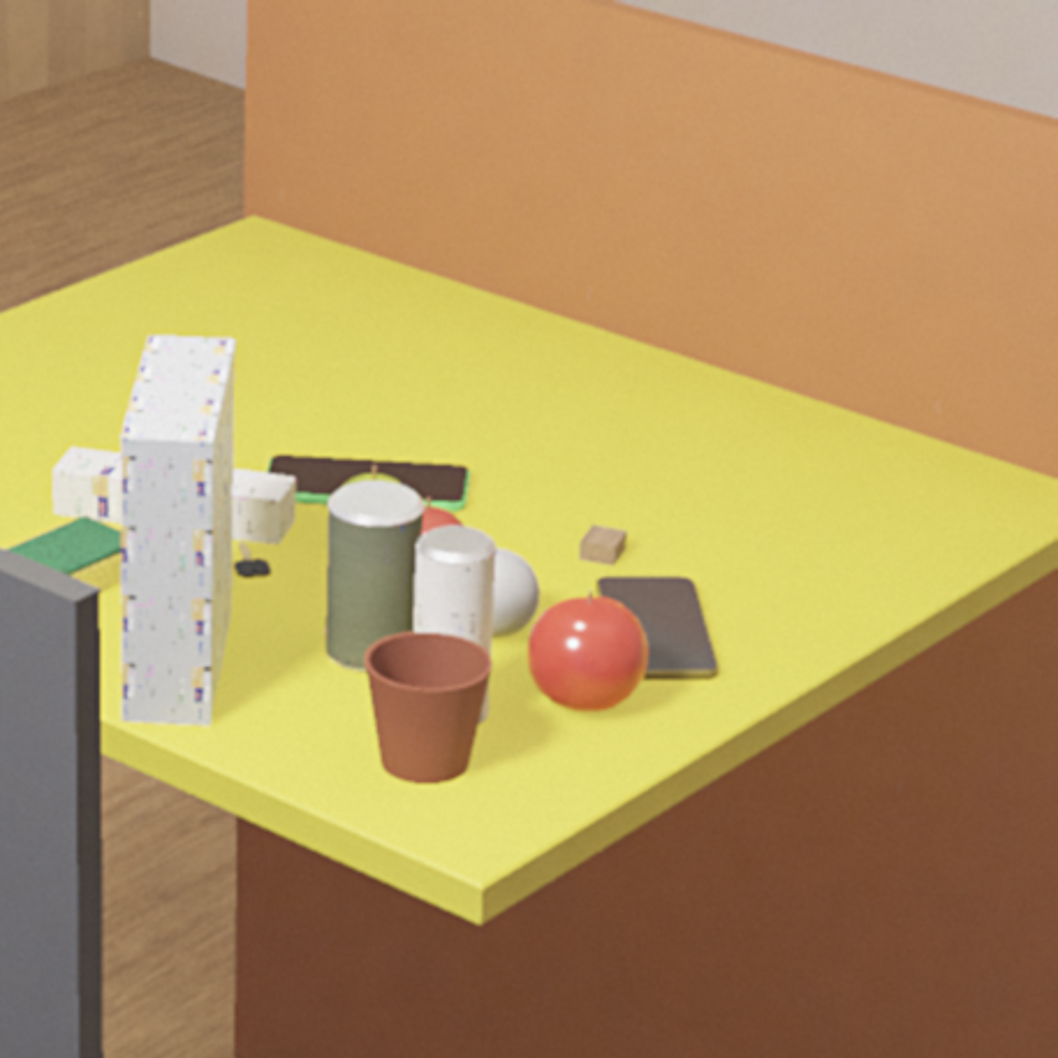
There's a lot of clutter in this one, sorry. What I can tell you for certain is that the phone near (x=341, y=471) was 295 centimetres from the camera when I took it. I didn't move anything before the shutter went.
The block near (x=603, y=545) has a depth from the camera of 282 centimetres.
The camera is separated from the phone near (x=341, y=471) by 295 centimetres.
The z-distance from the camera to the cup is 248 centimetres.
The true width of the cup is 7 centimetres.
